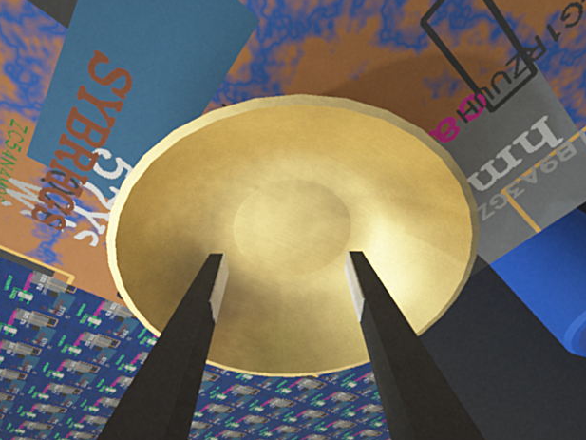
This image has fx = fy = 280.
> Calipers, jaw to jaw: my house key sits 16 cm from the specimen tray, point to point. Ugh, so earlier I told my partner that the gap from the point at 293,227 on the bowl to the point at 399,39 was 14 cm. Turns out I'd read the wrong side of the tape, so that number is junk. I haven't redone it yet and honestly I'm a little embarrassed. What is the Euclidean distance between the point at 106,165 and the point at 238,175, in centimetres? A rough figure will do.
Straight line: 7 cm.
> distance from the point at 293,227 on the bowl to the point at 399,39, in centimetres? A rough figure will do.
roughly 10 cm
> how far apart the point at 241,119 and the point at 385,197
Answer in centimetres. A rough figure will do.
Roughly 9 cm in a straight line.
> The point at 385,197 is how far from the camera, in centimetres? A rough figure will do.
About 15 cm from the camera.
